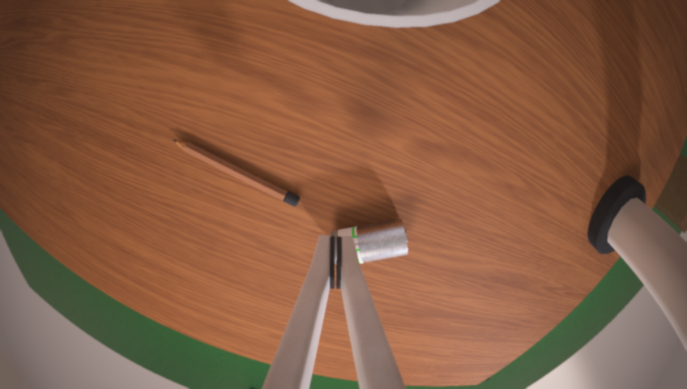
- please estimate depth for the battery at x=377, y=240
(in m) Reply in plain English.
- The camera sees the battery at x=377, y=240 at a depth of 0.171 metres.
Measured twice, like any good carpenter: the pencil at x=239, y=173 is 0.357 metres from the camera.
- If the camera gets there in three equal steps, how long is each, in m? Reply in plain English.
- It works out to 0.119 metres.
